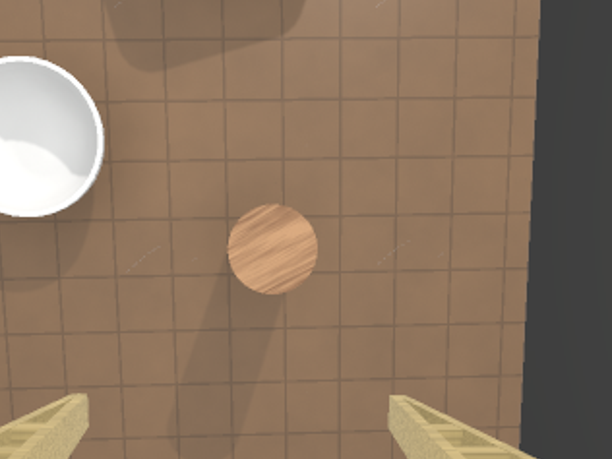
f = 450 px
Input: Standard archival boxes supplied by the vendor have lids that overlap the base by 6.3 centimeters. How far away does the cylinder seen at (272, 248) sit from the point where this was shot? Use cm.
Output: The cylinder seen at (272, 248) sits about 23.7 centimeters away.
